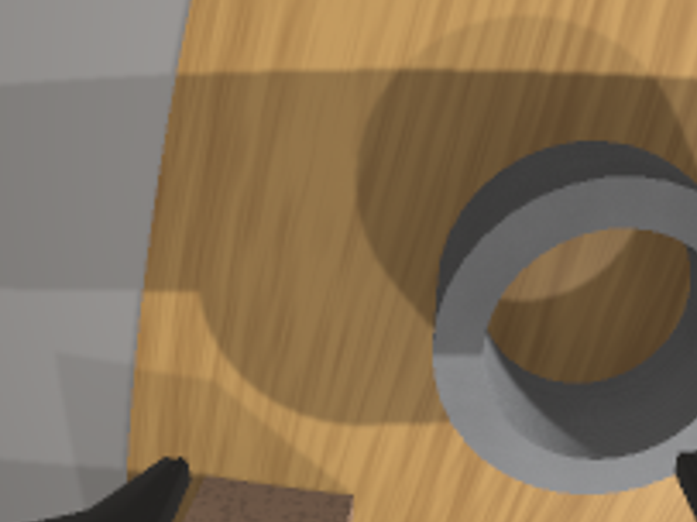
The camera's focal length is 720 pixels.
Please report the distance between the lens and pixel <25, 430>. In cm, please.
About 30.3 centimeters from the camera.
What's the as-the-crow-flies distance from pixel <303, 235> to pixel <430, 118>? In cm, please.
Roughly 5.9 centimeters in a straight line.
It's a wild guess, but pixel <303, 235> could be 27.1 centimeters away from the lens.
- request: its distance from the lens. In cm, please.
I'd say 24.8 centimeters.
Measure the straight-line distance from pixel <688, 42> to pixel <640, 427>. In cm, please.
It's about 12.6 centimeters.
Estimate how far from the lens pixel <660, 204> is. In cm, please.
Looks like 17.8 centimeters.
